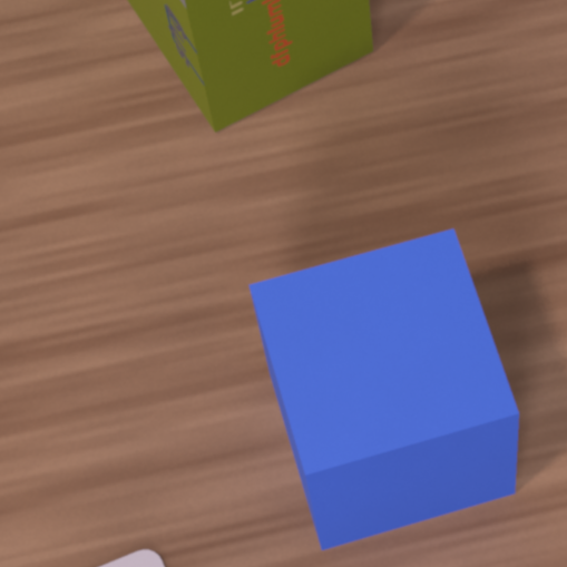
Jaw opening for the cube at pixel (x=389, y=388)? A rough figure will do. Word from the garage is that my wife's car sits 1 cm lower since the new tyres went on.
approx. 4 cm
